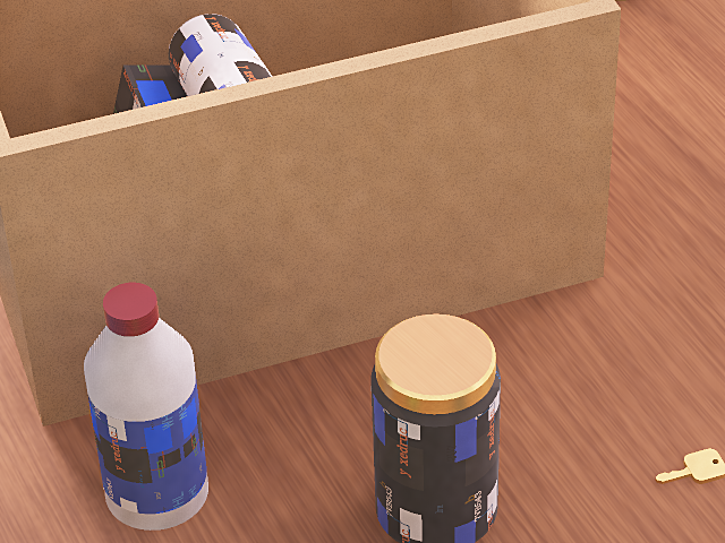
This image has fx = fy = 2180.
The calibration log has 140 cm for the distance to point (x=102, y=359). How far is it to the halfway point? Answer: It works out to 70 cm.
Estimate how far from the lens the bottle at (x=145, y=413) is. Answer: That's 140.5 cm.
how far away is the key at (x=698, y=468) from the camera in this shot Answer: The camera is 150.6 cm from the key at (x=698, y=468).
